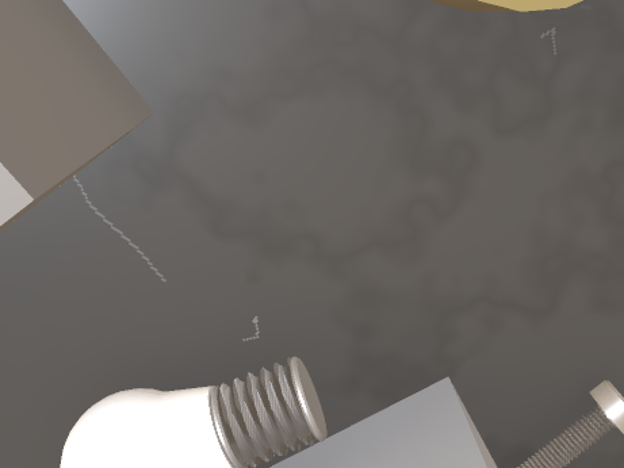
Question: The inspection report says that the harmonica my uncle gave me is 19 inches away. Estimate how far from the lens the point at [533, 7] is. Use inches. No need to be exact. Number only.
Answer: 4

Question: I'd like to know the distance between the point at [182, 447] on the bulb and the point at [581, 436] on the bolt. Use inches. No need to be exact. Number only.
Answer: 3

